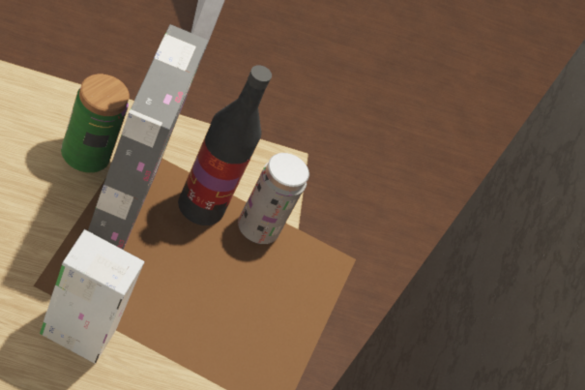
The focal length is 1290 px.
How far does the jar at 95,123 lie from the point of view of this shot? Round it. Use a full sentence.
The jar at 95,123 has a depth from the camera of 1.9 meters.
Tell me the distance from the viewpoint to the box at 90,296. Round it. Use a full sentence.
The camera is separated from the box at 90,296 by 1.7 meters.
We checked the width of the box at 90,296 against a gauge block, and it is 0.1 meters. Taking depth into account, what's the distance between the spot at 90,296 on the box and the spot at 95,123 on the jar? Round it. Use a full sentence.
Measured in 3D, the distance from the spot at 90,296 on the box to the spot at 95,123 on the jar is 0.3 meters.
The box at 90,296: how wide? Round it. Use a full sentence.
The box at 90,296 has a width of 0.1 meters.
